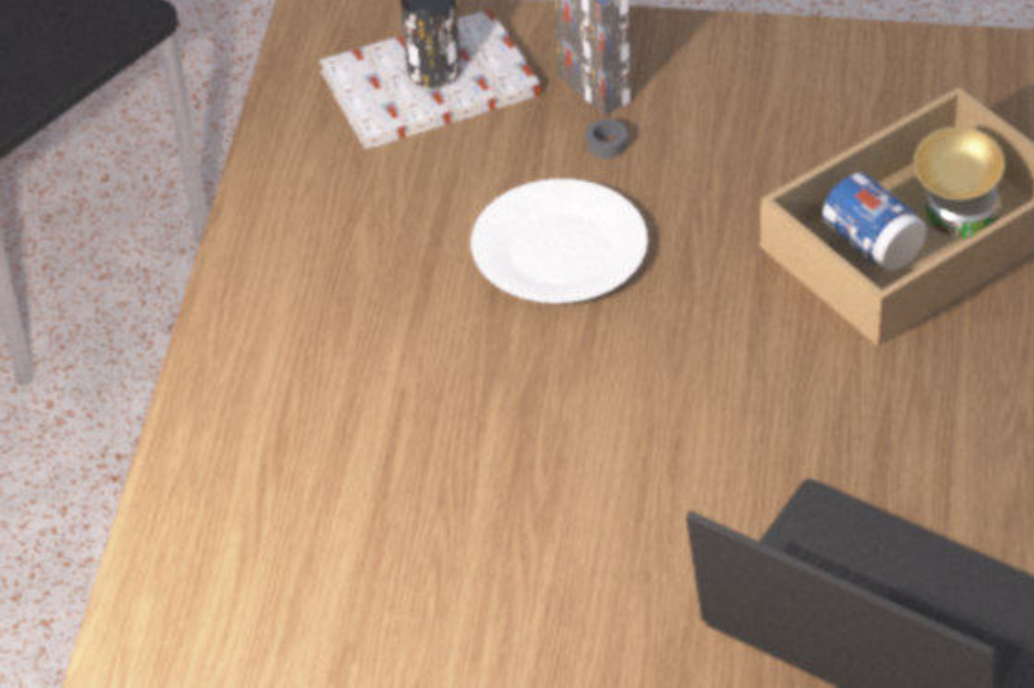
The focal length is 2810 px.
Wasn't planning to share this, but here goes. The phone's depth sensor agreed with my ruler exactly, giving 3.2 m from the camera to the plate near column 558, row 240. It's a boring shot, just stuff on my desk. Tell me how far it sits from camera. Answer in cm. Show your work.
Distance = 320.0 cm, as given
There's nothing to calculate: the depth is 320.0 cm.
